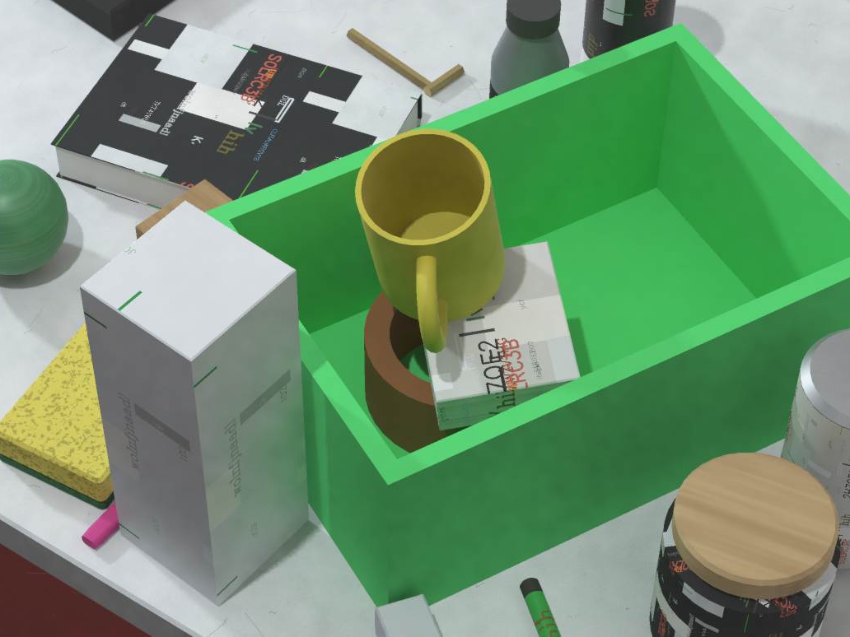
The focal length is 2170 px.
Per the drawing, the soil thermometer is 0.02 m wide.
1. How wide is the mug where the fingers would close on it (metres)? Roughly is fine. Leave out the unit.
0.06
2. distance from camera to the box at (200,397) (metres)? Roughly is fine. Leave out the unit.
0.99
